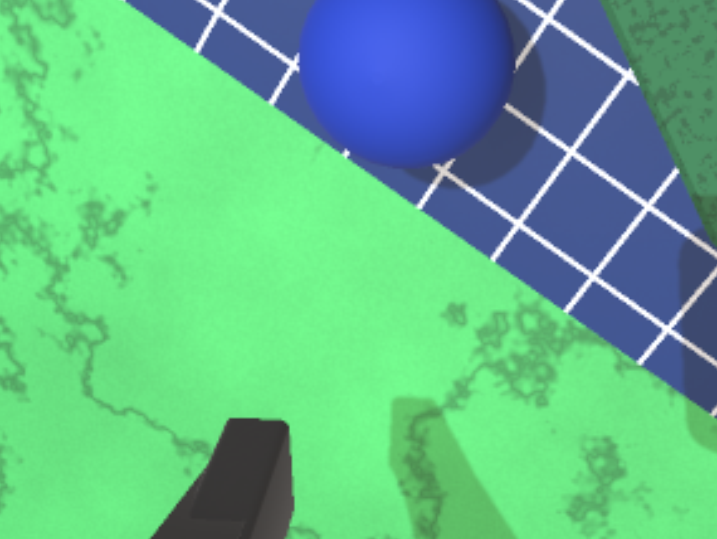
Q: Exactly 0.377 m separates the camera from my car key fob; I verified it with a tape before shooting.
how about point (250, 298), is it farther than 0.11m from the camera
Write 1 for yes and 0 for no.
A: 1
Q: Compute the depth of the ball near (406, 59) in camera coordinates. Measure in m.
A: The camera depth at the ball near (406, 59) is 0.122m.
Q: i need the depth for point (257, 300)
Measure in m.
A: The z-distance from the camera to point (257, 300) is 0.175m.
